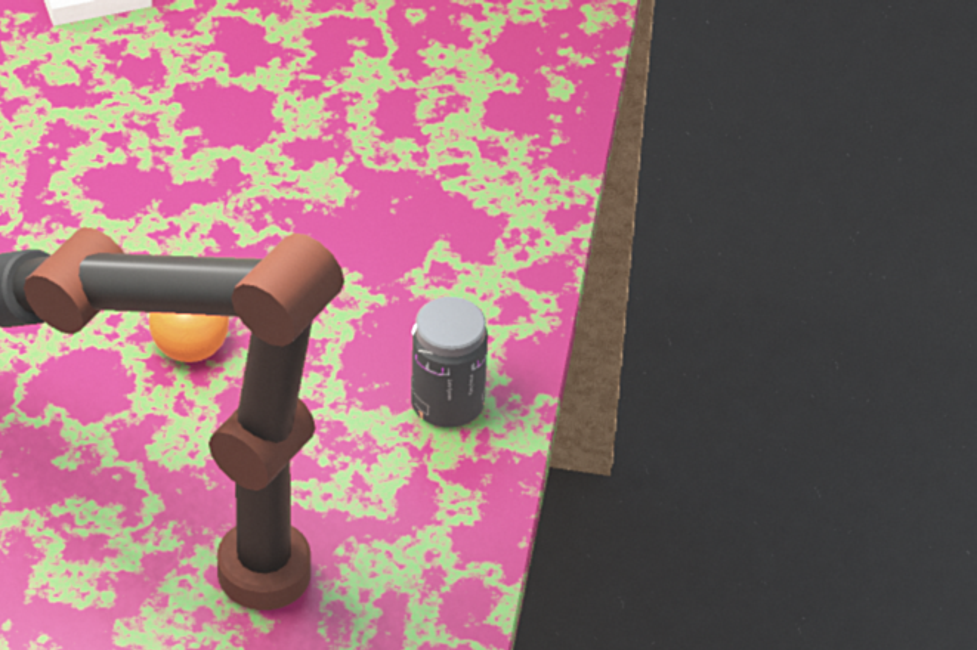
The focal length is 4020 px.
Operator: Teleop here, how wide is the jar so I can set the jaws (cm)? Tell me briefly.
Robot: My estimate is 7 centimetres.
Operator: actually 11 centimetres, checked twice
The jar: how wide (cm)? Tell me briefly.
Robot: According to the information above, 11 centimetres.
